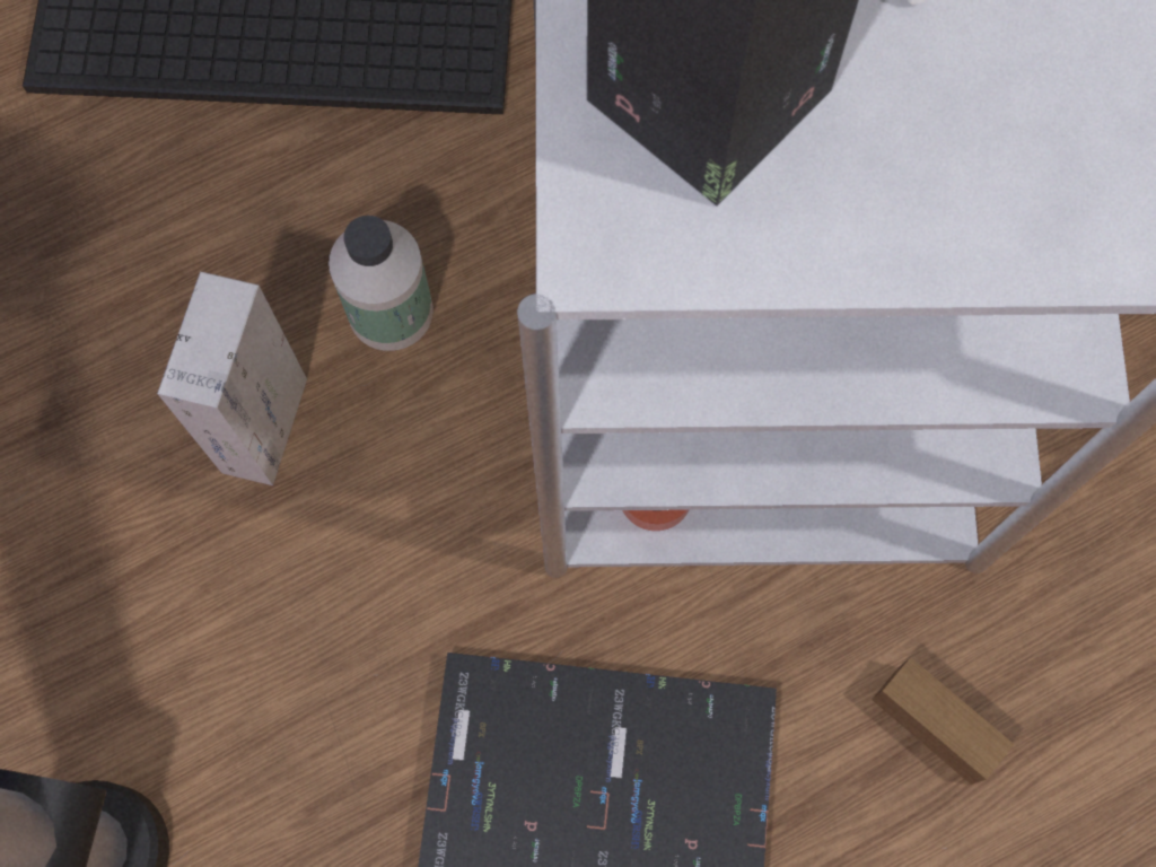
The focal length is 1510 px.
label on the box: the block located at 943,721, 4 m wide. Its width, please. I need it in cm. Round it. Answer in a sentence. Roughly 4 cm. The 4 m figure must have the wrong number or unit.
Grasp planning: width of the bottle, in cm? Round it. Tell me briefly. 6 cm
